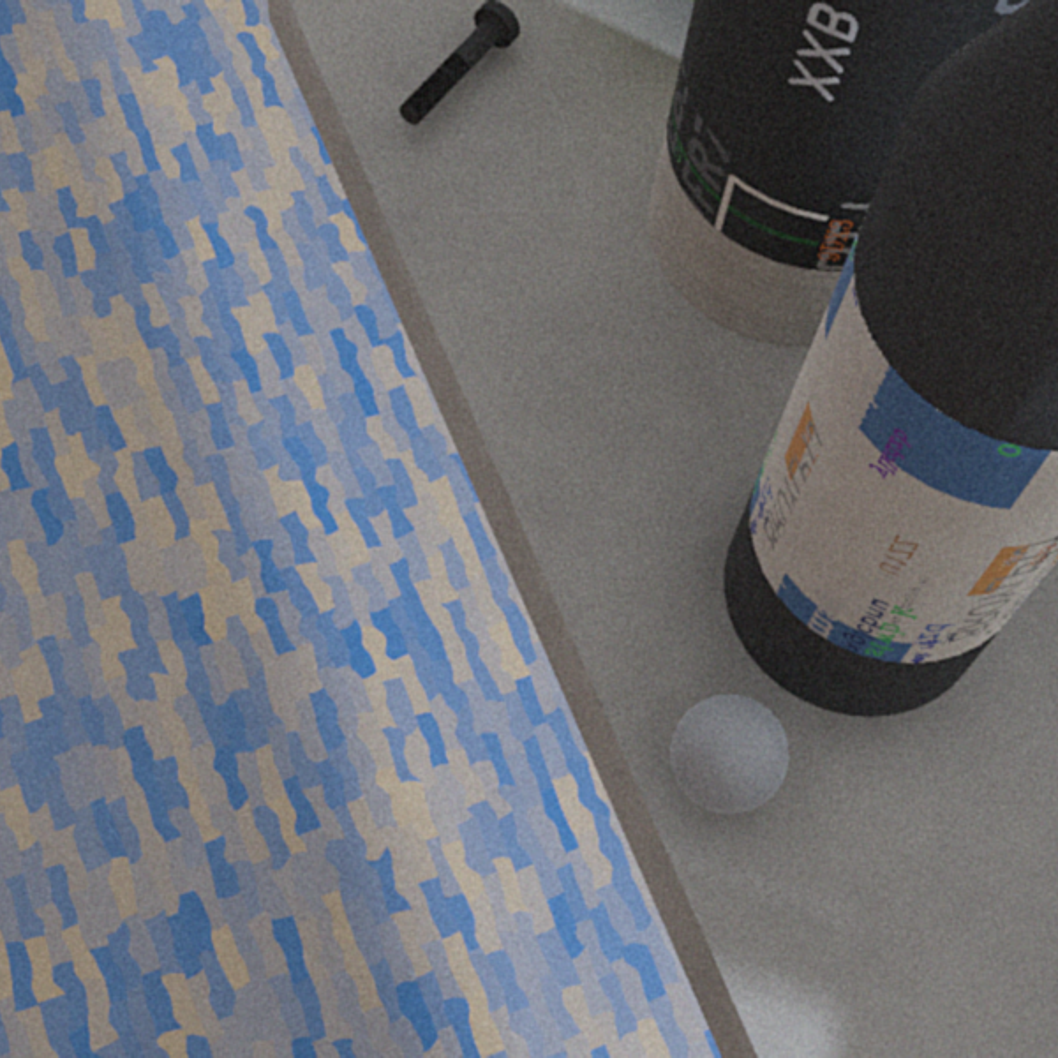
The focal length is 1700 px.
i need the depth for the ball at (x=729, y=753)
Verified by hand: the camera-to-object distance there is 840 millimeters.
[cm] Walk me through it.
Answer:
Depth = 84.0 cm (from the question)
There's nothing to calculate: the depth is 84.0 cm.
